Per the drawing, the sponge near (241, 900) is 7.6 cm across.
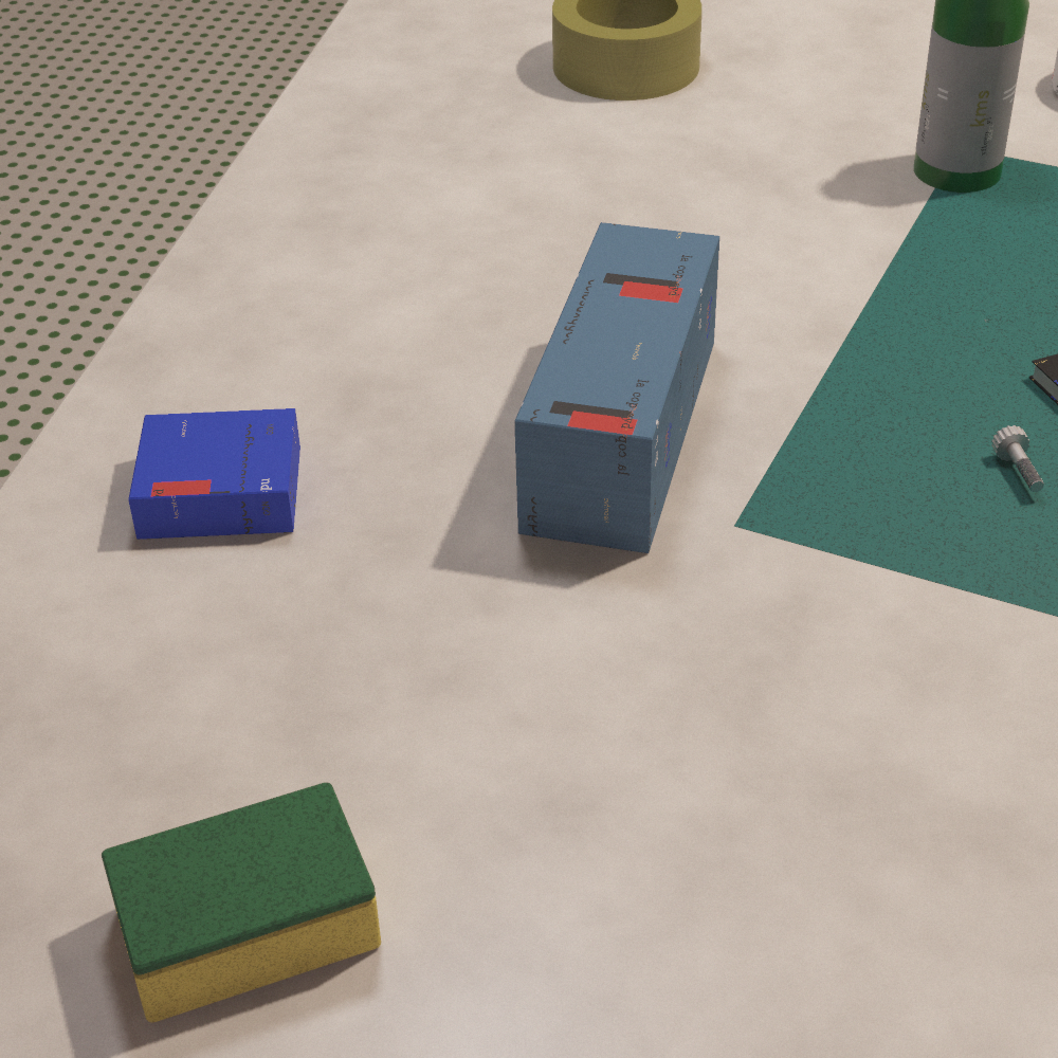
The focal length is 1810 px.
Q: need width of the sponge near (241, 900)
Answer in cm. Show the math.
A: Real size = 7.6 cm (your figure)
Answer: 7.6 cm
